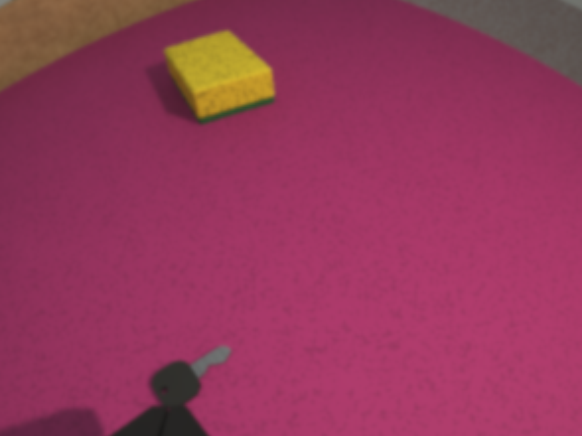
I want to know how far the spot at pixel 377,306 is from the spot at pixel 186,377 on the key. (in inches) approximately 4.3 inches
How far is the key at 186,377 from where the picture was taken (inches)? approximately 7.8 inches
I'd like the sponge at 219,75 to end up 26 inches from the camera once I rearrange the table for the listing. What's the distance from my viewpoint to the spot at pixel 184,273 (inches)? approximately 9.7 inches
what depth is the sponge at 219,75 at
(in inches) approximately 13.3 inches
